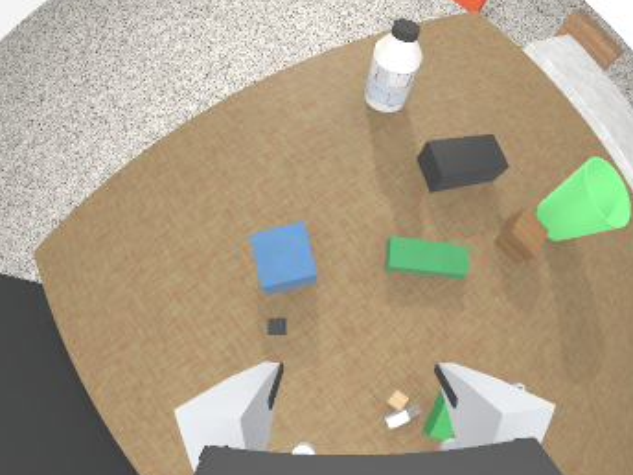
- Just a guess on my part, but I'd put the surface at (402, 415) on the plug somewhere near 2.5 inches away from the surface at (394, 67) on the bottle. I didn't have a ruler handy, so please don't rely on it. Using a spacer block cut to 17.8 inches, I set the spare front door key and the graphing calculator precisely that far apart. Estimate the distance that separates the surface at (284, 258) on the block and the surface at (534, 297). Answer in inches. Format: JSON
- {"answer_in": 12.3}
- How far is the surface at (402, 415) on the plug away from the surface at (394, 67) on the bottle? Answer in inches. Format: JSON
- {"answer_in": 15}
